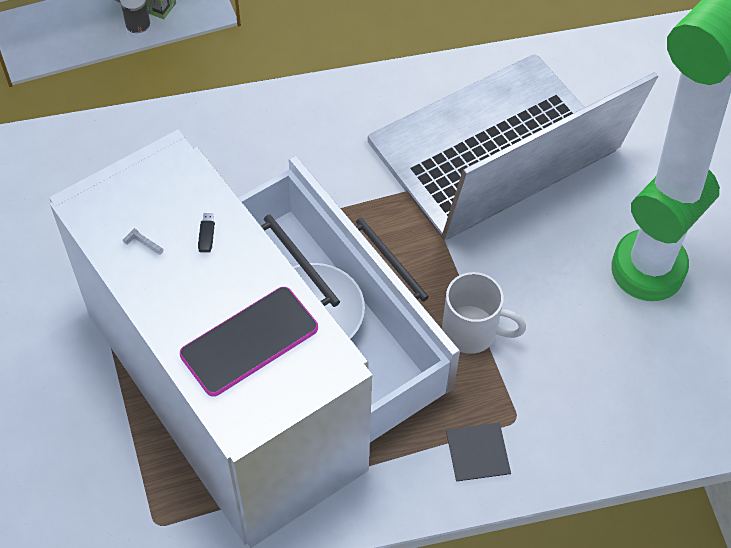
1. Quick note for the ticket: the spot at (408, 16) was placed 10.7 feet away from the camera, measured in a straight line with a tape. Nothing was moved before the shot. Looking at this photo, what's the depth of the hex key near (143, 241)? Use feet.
4.8 feet.
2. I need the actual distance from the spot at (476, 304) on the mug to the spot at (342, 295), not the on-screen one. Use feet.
0.6 feet.
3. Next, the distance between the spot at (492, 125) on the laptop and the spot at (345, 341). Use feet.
1.9 feet.
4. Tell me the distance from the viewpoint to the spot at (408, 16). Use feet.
10.7 feet.
